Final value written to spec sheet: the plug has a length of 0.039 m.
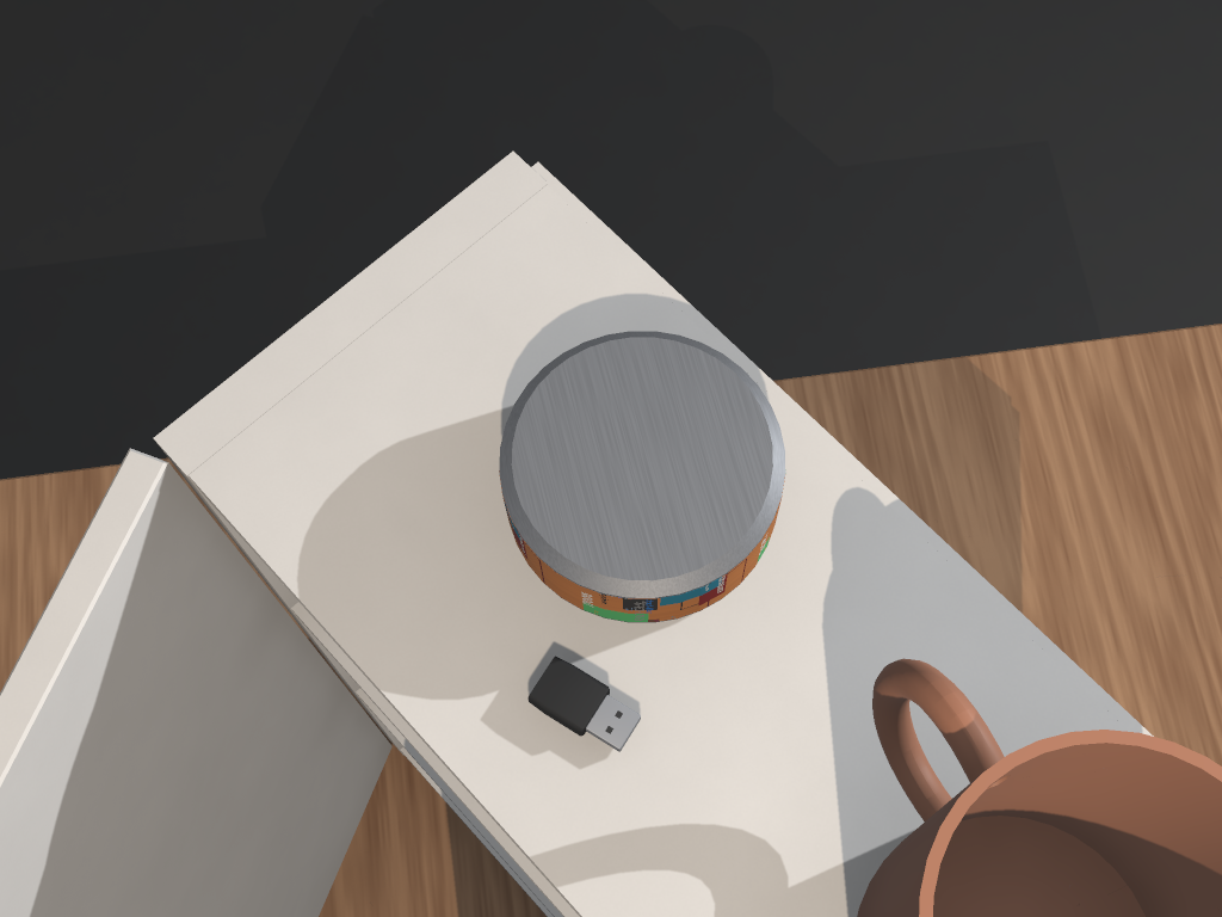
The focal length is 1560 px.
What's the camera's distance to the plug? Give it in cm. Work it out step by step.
Actual size ≈ 3.9 cm (your figure)
Endpoints: (541, 678), (631, 734)
Size in the image = √((631 - 541)² + (734 - 678)²) = 106 px
Distance = focal length · actual size / size in the image = 1560 · 3.9 / 106 = 57.4 cm
